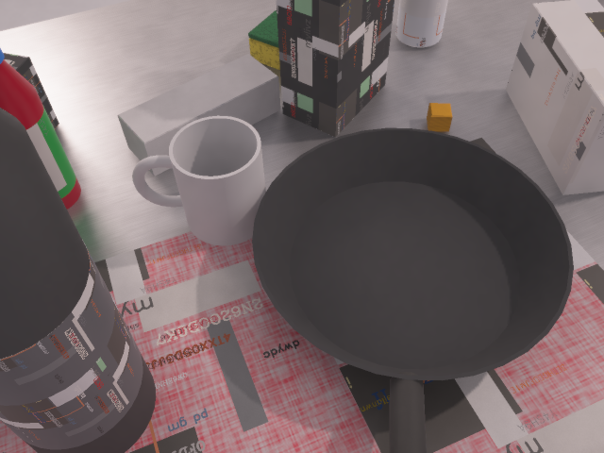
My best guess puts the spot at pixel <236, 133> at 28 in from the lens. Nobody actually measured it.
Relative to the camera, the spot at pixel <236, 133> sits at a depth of 19 in.
